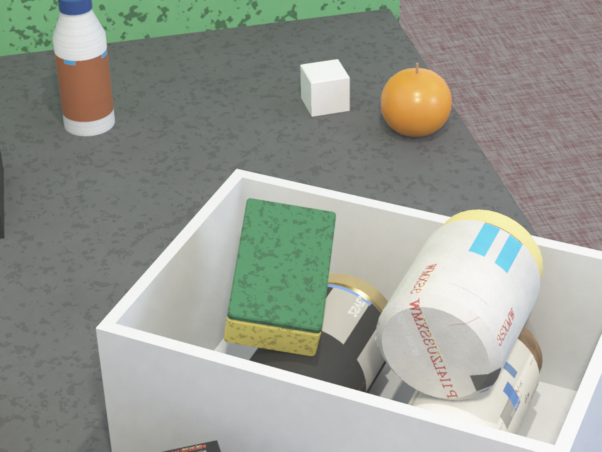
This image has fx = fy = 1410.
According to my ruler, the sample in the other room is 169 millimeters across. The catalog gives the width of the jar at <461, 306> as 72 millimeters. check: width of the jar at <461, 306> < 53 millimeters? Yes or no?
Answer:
no
